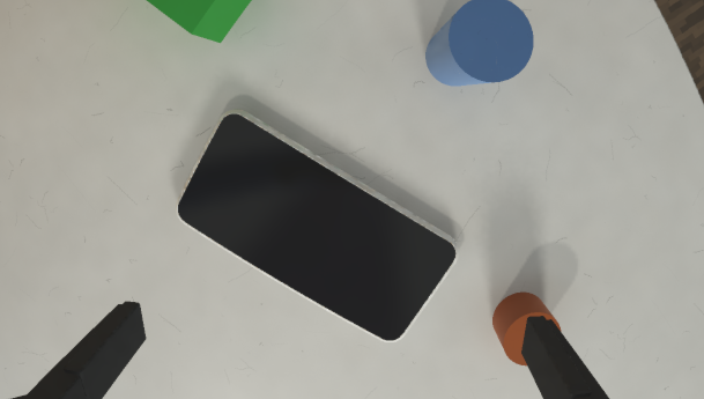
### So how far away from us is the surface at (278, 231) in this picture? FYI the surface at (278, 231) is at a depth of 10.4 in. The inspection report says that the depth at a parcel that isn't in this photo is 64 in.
10.4 in

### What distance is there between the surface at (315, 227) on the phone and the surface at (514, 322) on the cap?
Approx. 4.6 in

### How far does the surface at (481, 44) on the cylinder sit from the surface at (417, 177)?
Approx. 4.2 in

